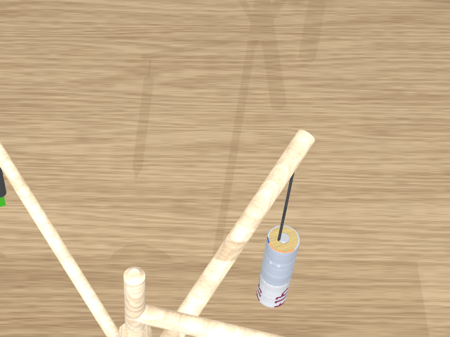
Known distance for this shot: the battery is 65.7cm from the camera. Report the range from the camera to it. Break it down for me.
Distance ≈ 65.7 cm, as given
There's nothing to calculate: the depth is 65.7 cm.
